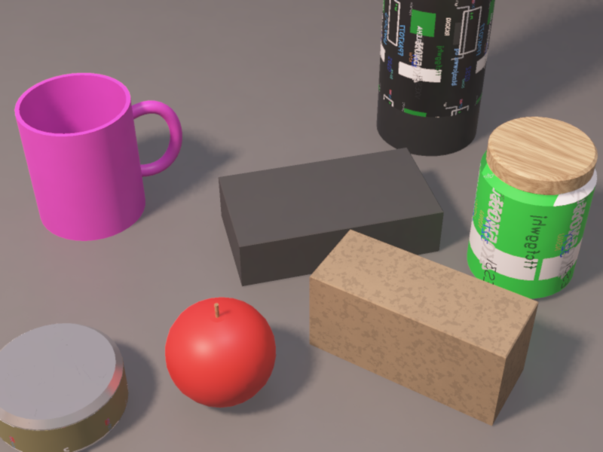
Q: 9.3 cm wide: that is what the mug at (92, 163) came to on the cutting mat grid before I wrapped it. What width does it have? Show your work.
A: Actual size ≈ 9.3 cm (your figure)
So the width is 9.3 cm.
